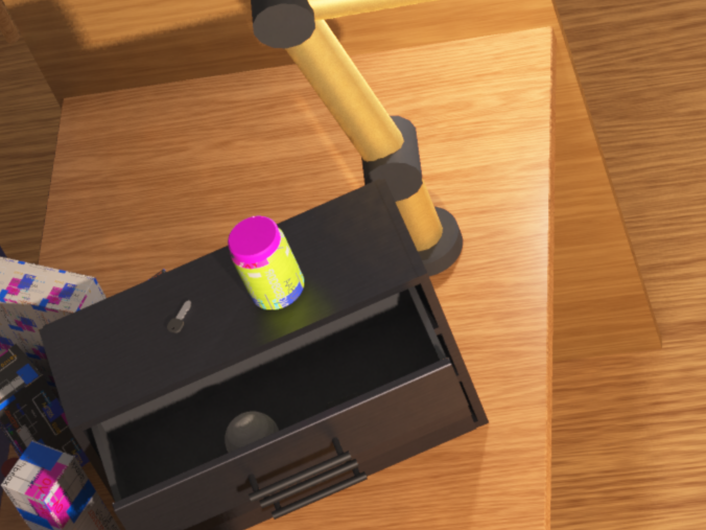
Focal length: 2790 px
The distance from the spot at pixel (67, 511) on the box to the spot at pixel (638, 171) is 1.66 metres.
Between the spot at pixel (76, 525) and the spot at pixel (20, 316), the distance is 0.28 metres.
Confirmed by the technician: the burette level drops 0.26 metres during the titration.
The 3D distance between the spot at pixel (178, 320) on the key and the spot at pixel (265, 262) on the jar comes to 0.16 metres.
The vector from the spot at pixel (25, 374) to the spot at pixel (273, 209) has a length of 0.5 metres.
